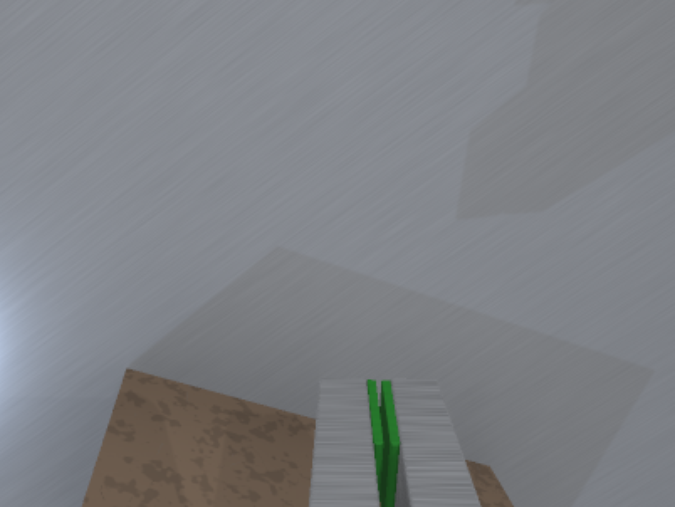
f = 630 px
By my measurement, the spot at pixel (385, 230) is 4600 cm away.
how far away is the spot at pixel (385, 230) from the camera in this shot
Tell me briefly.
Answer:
That 4600 cm doesn't fit this picture. I'd estimate 15.3 cm.
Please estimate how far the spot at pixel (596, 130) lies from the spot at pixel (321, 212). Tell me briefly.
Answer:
About 6.8 cm, straight-line.
